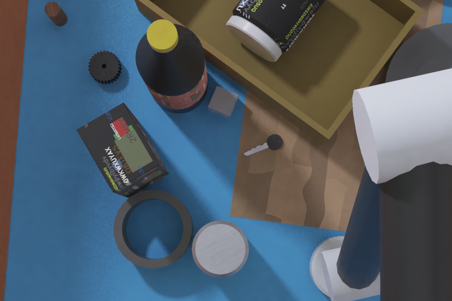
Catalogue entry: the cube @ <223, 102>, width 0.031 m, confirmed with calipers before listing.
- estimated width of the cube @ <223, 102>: 0.031 m.
